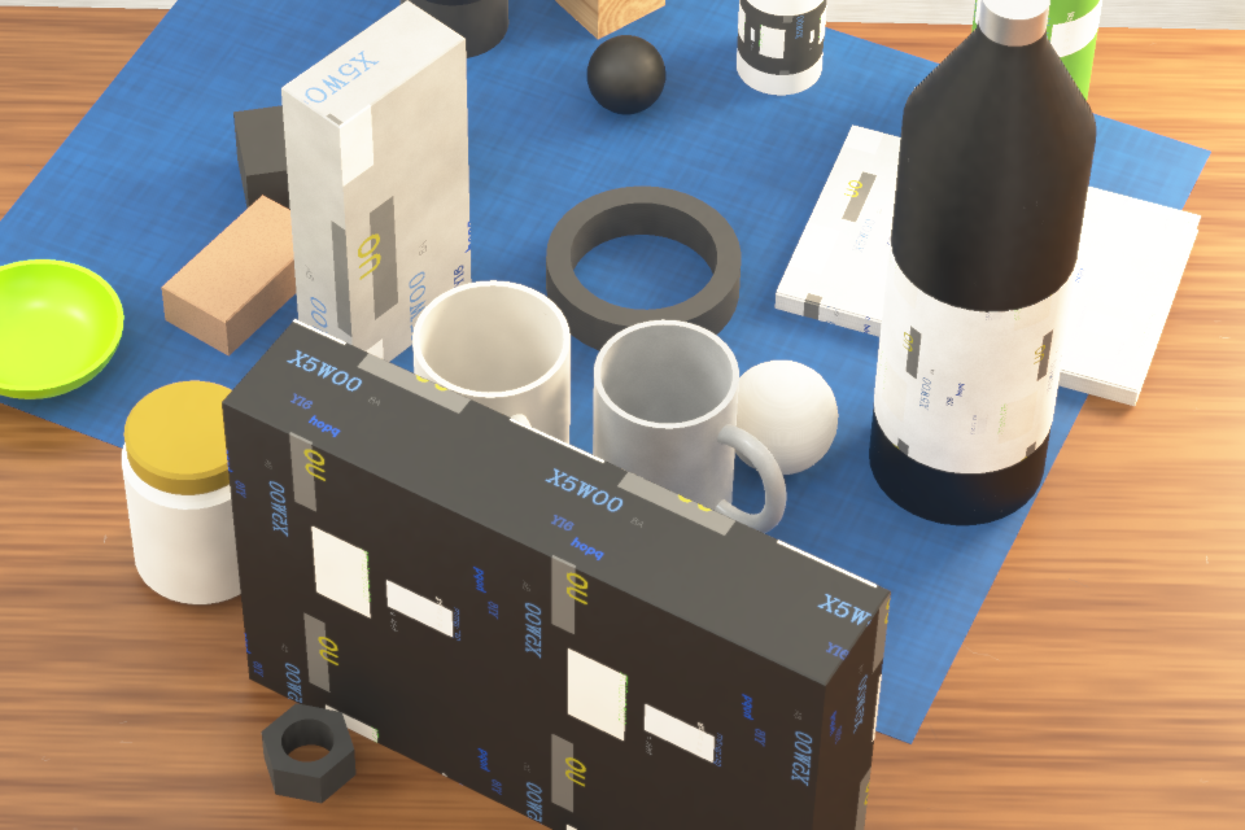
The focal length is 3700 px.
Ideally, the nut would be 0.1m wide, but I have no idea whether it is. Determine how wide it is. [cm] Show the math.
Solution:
Depth ≈ 169.9 cm
Endpoints: (267, 765), (350, 740)
Apparent span = sqrt((350 - 267)^2 + (765 - 740)^2) = 87 px
Actual span = depth * apparent span / focal length = 169.9 * 87 / 3700 = 4.0 cm
